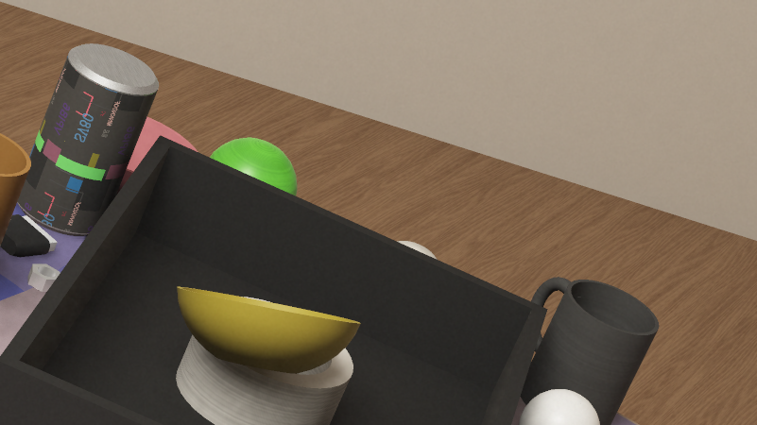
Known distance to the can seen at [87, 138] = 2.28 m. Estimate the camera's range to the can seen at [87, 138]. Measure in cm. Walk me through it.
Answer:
Distance = 228.0 cm (as stated)
There's nothing to calculate: the depth is 228.0 cm.
